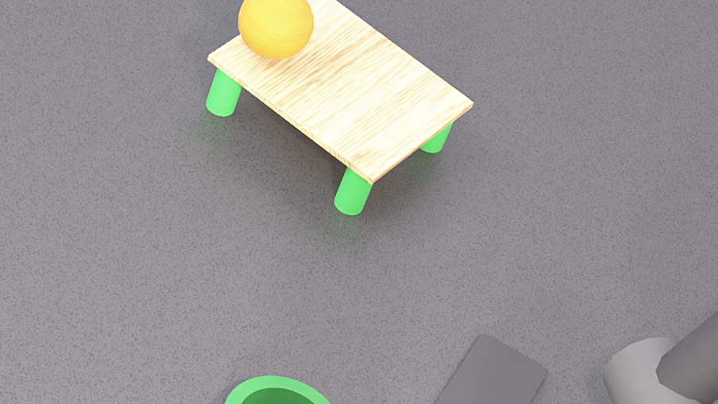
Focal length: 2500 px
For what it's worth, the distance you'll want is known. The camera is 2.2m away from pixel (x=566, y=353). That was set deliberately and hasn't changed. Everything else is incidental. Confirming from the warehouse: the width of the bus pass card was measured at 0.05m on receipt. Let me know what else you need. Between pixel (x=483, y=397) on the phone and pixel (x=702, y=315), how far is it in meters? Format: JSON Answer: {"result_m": 0.27}
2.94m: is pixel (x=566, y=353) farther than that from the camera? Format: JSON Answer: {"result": false}
